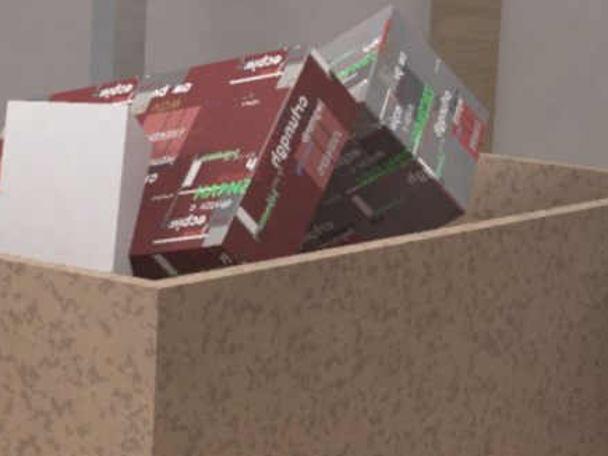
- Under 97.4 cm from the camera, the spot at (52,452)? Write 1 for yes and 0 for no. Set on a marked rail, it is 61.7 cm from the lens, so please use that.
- 1.
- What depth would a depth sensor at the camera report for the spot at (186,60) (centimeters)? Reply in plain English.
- It's 306.6 cm away.
